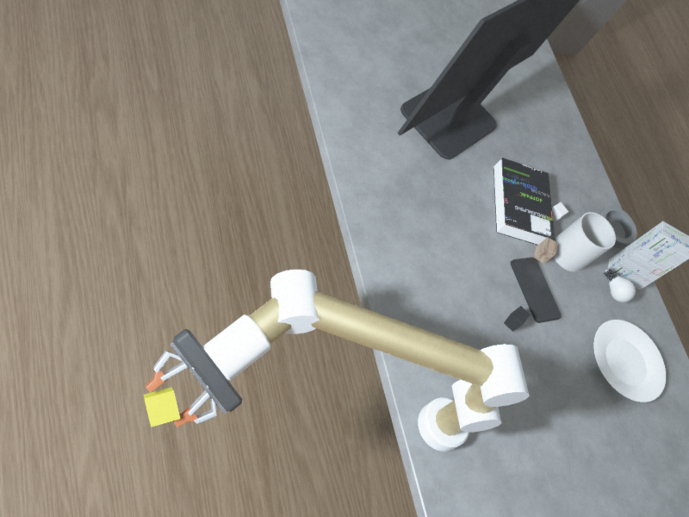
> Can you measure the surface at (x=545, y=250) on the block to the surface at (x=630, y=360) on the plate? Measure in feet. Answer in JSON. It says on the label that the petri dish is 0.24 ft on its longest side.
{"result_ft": 1}
